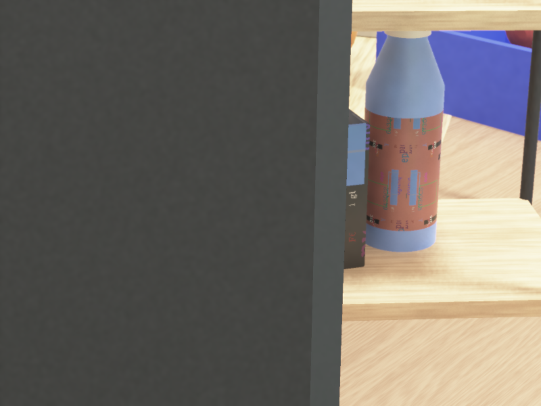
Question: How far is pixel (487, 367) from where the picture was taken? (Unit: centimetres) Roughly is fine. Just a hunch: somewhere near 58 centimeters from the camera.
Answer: Maybe 75 centimeters.

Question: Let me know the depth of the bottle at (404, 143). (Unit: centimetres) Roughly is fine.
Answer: 85 centimeters, roughly.

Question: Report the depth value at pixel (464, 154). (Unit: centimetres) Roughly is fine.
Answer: The depth is 111 centimeters.

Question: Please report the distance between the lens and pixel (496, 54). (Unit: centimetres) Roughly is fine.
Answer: Its depth is about 115 centimeters.

